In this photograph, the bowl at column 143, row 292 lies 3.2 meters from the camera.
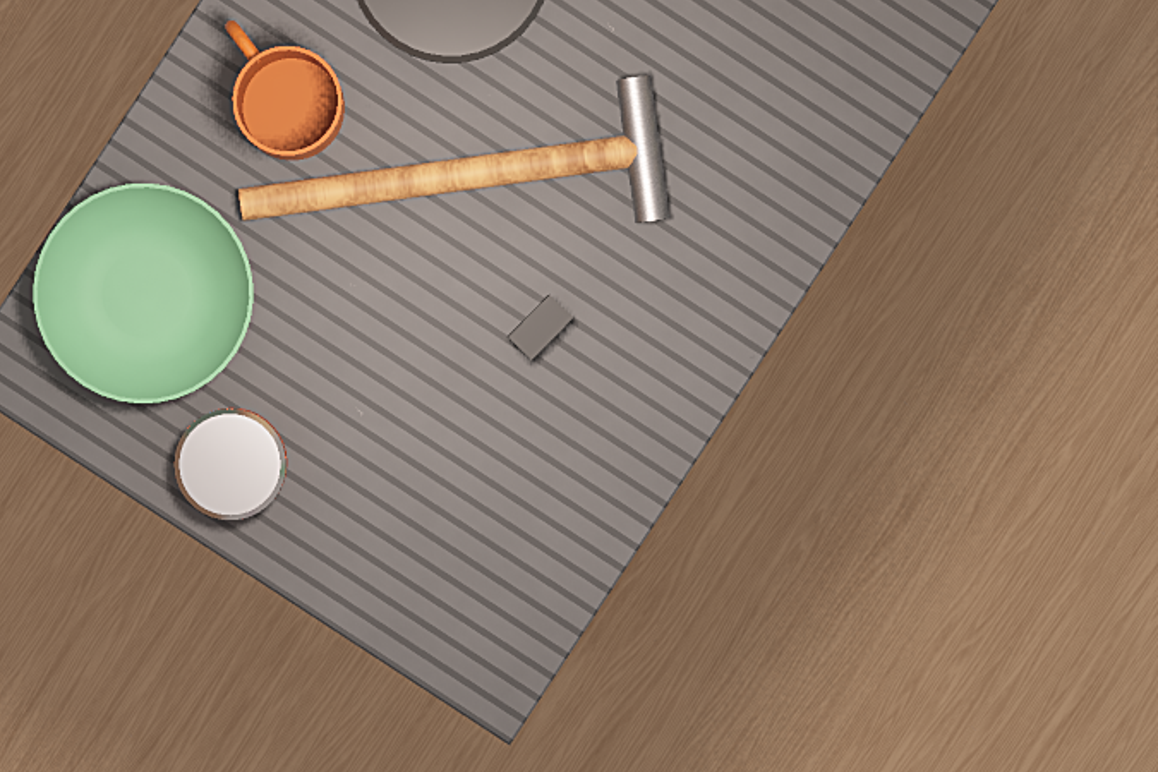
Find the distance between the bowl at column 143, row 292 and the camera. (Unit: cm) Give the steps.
Depth ~ 320.0 cm (from the question)
No estimate is needed, so the answer is 320.0 cm.
